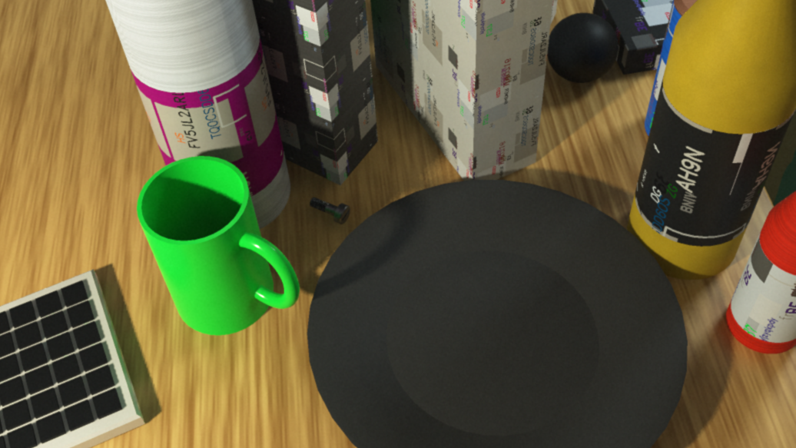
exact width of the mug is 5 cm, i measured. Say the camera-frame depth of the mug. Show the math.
Actual size = 5.0 cm (as stated)
Opposite edges: (160, 268), (257, 222)
Size in the image = sqrt((257 - 160)^2 + (268 - 222)^2) = 107 px
Focal length ≈ 930 px
Distance = focal length * actual size / size in the image = 930 * 5.0 / 107 = 43.5 cm
